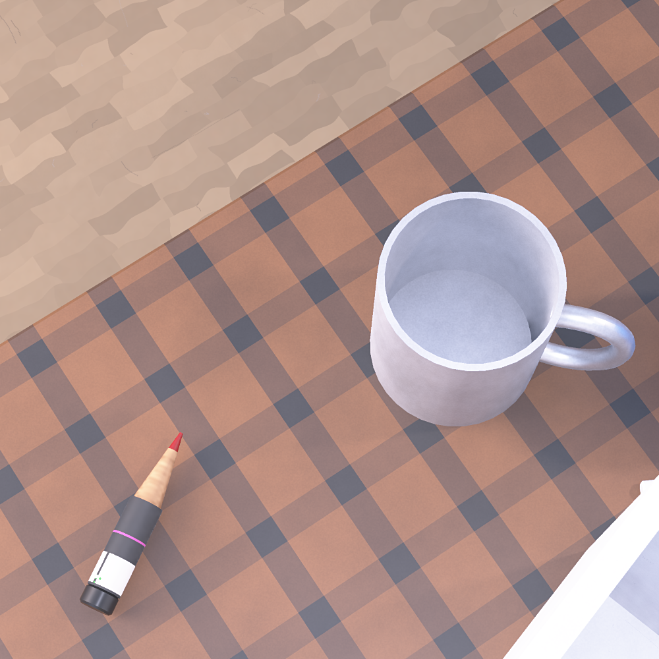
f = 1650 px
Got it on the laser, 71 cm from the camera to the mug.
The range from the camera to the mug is 71 cm.
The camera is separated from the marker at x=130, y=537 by 67 cm.
